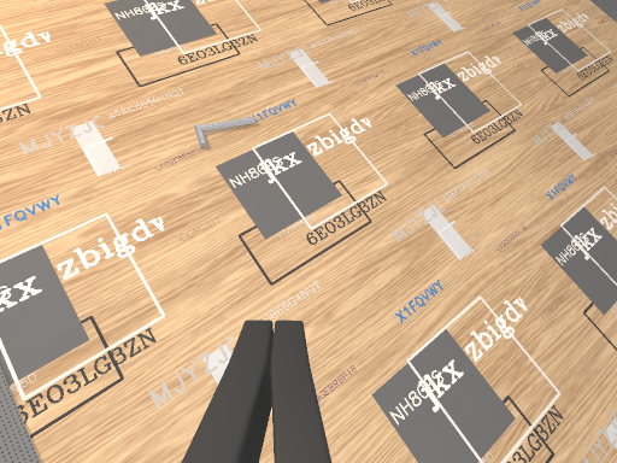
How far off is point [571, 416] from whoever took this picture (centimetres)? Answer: 25.9
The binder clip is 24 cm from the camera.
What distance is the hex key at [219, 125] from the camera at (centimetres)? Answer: 29.8
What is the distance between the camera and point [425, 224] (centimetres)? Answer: 30.3
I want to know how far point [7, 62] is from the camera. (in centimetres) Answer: 29
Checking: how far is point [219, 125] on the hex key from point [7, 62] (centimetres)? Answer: 18.3
